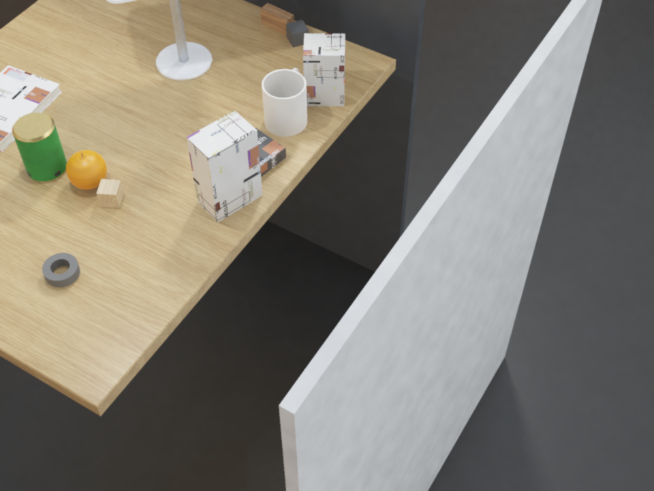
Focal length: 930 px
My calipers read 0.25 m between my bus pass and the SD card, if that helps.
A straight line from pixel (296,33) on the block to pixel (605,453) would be 1.26 m long.
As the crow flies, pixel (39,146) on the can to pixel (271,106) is 0.42 m.
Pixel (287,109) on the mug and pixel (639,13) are 2.11 m apart.
